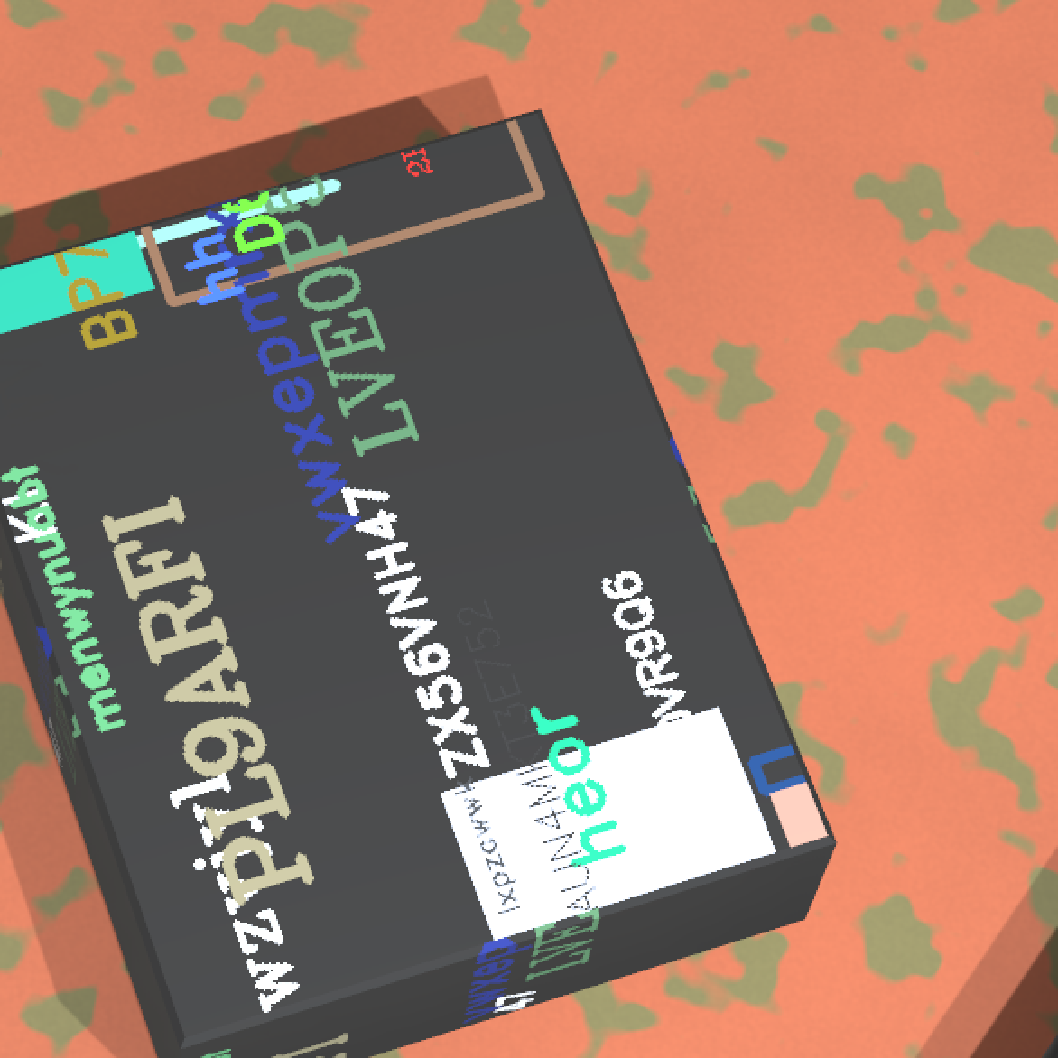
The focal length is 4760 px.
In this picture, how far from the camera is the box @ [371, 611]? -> 50.5 centimeters
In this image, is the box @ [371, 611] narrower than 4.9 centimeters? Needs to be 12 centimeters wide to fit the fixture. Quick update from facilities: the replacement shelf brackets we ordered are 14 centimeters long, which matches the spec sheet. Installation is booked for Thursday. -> no
